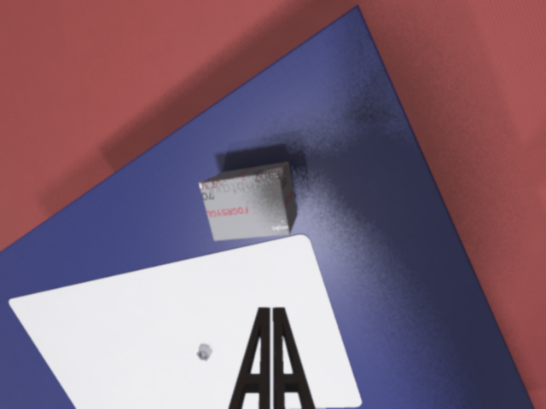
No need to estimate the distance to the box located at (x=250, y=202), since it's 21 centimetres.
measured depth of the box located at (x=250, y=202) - 21 centimetres
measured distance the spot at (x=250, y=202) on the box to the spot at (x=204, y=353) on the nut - 24 centimetres
